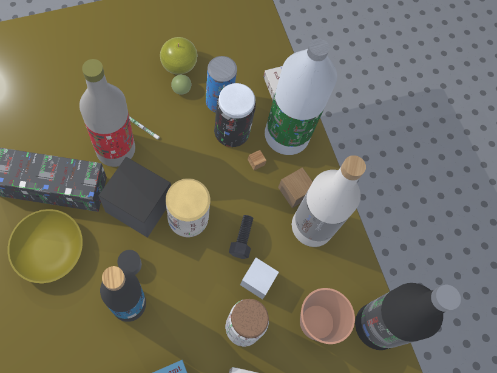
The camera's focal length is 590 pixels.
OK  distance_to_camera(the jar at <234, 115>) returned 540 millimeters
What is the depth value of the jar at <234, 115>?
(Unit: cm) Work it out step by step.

Distance from the camera ≈ 54.0 cm (given)
Answer: 54.0 cm
